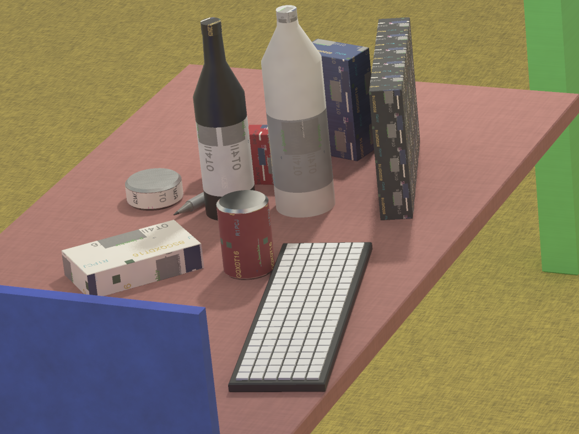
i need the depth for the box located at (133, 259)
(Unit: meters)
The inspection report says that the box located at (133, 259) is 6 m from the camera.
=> 6
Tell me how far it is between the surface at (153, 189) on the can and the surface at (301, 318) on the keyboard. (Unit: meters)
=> 0.6
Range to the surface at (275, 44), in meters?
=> 6.1
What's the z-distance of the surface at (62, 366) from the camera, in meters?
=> 5.2
